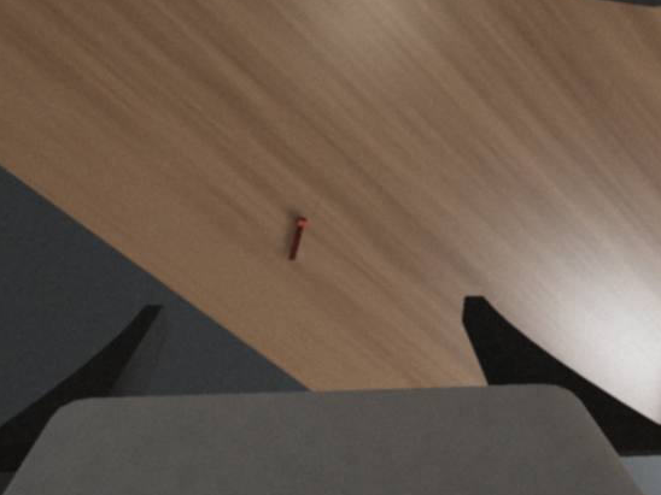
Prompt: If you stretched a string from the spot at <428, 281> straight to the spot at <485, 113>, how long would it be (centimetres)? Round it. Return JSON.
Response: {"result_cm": 8}

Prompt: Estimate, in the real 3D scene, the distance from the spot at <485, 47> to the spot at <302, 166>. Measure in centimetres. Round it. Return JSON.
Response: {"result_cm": 8}

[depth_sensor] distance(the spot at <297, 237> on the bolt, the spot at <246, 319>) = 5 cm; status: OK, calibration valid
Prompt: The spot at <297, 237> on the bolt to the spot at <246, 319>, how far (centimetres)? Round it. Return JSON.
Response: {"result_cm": 5}

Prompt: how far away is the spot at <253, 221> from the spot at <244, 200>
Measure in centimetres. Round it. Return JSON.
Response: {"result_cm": 1}

